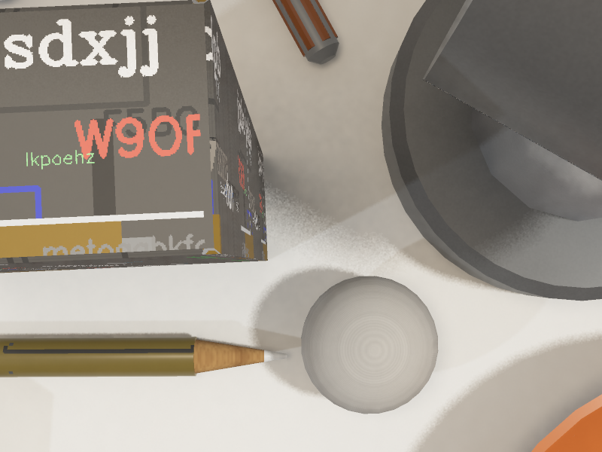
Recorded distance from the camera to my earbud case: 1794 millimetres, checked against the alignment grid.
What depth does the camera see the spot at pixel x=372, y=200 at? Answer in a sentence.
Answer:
The depth is 306 millimetres.
